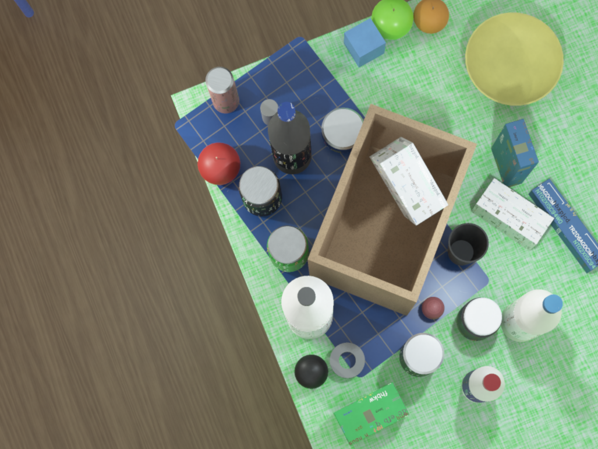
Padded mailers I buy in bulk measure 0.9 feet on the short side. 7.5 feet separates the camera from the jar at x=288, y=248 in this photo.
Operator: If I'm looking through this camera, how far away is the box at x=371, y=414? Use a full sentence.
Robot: The z-distance from the camera to the box at x=371, y=414 is 7.3 feet.
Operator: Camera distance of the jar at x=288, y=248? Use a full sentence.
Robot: The distance from the camera to the jar at x=288, y=248 is 7.5 feet.
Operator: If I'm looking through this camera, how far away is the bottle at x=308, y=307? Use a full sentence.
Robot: The distance between the lens and the bottle at x=308, y=307 is 6.7 feet.
